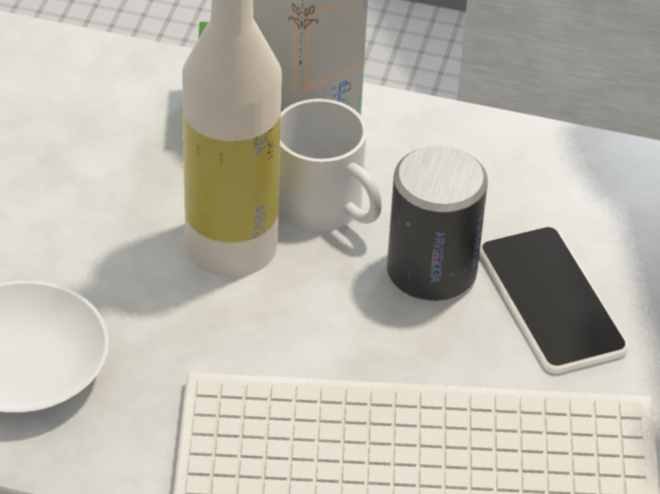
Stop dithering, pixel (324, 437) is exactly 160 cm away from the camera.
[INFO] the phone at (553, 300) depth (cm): 172
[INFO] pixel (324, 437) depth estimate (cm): 160
